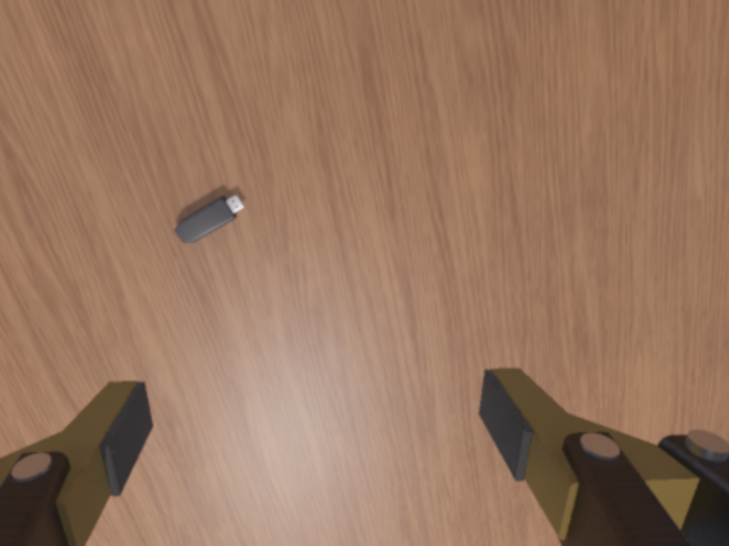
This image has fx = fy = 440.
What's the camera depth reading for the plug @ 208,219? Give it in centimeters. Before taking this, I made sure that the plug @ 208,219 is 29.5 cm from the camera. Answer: The camera is 29.5 cm from the plug @ 208,219.
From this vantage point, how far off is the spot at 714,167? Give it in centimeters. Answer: 33.2 cm.
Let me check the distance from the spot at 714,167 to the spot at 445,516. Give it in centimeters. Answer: Straight line: 35.7 cm.
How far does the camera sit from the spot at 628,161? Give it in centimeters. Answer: 32.3 cm.
